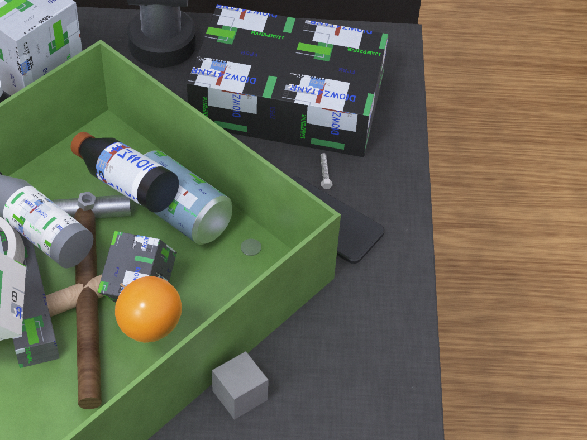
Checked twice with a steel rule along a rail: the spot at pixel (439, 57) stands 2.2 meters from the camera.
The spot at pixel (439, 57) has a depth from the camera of 2.2 meters.
